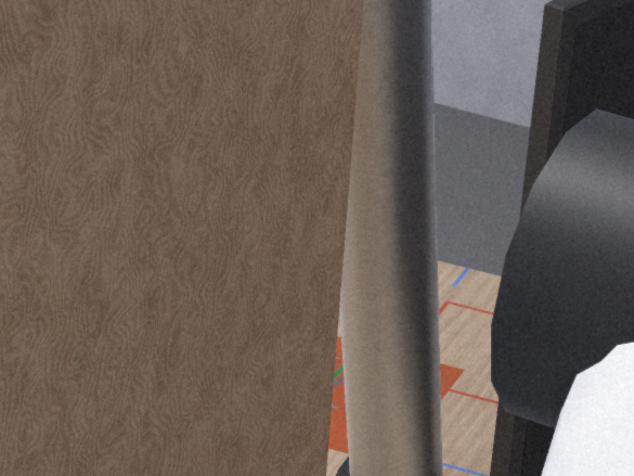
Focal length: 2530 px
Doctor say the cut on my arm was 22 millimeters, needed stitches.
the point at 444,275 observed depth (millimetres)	1614
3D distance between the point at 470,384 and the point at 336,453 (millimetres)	117
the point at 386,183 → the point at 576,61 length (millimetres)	139
